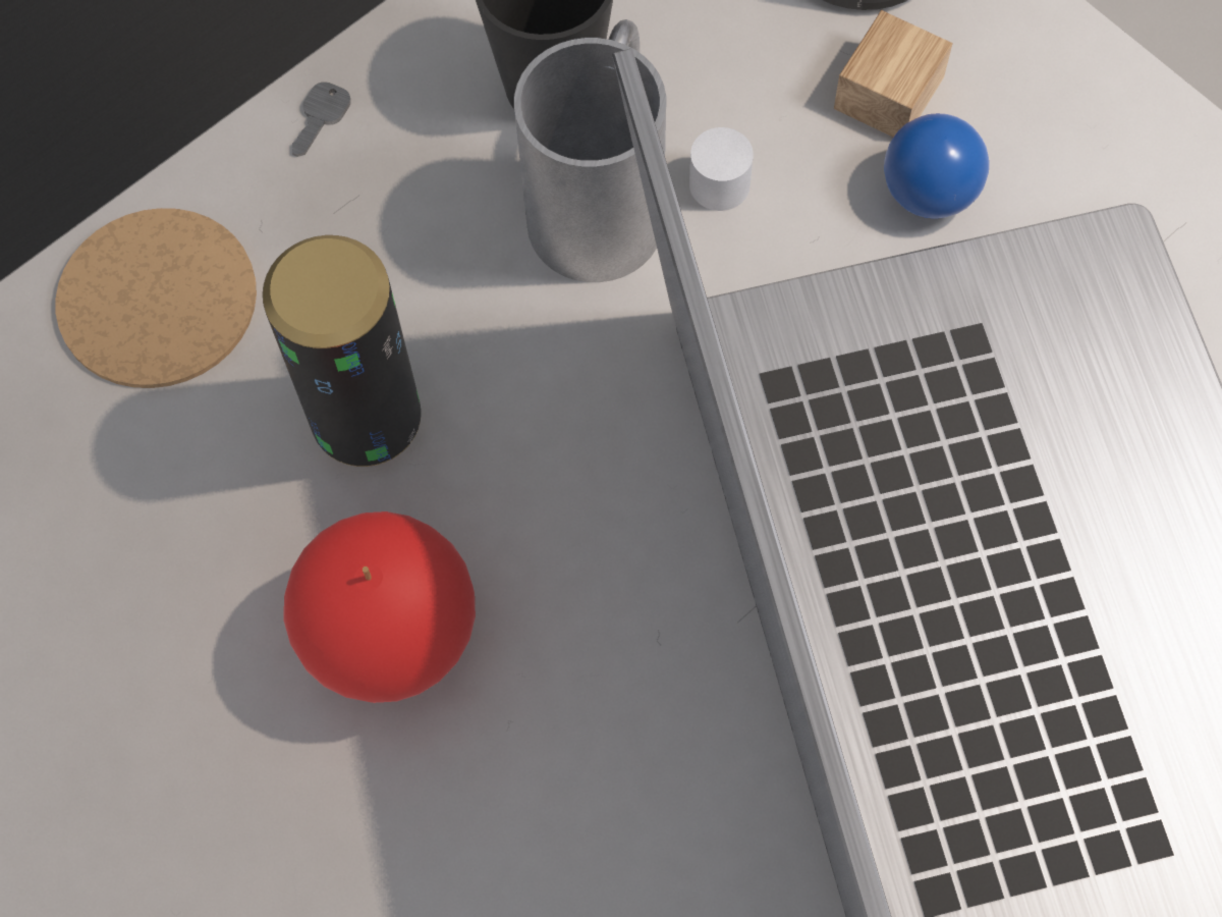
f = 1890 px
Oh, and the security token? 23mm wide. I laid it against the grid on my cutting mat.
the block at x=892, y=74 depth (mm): 944
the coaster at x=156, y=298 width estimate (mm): 98
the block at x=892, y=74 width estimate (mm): 45
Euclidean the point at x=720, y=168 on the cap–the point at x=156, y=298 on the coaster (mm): 284
